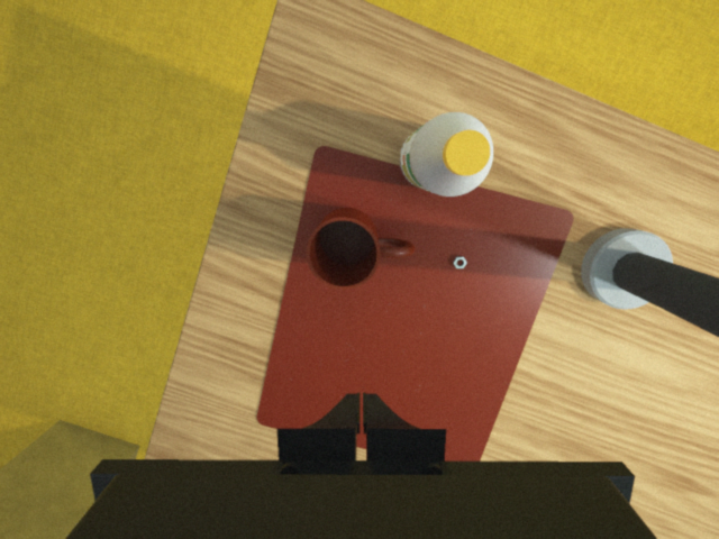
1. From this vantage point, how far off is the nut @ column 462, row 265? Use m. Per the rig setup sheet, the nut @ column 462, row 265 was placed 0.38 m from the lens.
0.38 m
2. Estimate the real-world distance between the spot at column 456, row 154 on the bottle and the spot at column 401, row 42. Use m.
approx. 0.173 m
